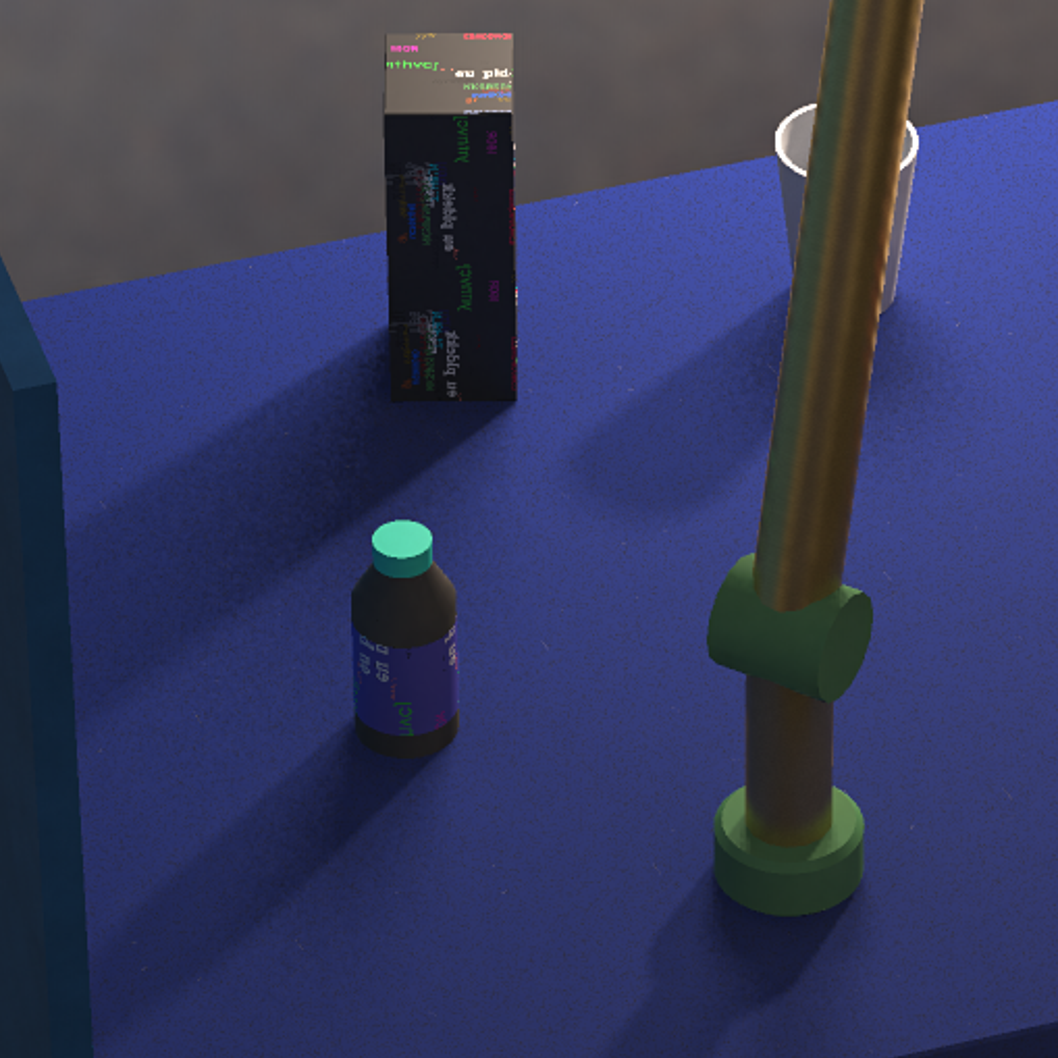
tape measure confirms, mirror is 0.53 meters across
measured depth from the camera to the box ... 4.75 meters
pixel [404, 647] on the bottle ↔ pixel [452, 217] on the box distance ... 0.3 meters
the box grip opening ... 0.07 meters
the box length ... 0.2 meters
